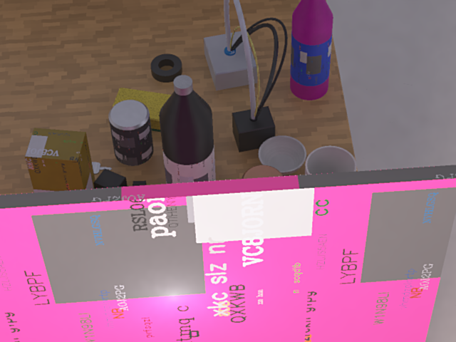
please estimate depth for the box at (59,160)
I'd say 1.81 meters.
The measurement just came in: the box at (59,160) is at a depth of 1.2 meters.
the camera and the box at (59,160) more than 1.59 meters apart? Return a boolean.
false
